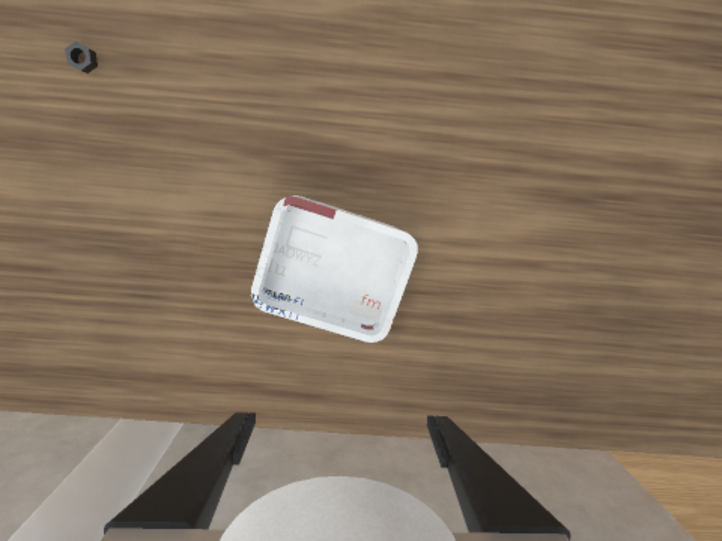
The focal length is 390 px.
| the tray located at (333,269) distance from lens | 0.31 m. |
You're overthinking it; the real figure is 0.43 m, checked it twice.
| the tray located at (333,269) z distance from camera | 0.43 m. |
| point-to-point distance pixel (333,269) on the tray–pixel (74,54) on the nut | 0.33 m. |
